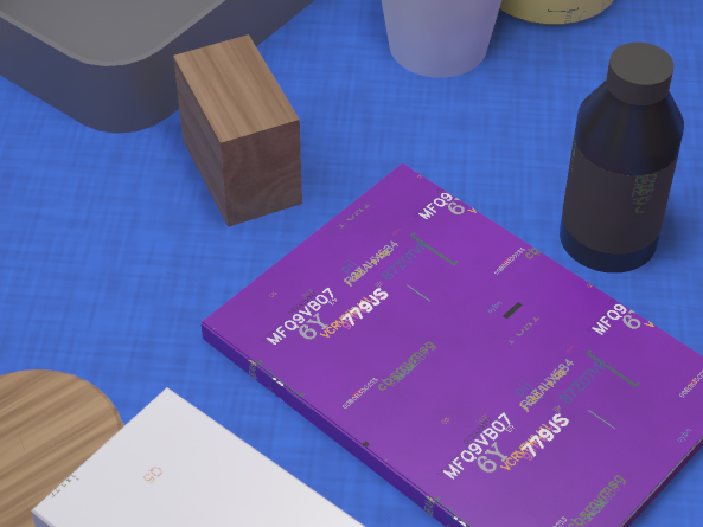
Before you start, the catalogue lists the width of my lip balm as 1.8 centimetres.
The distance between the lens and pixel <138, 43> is 88.9 centimetres.
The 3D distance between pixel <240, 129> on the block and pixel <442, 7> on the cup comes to 14.5 centimetres.
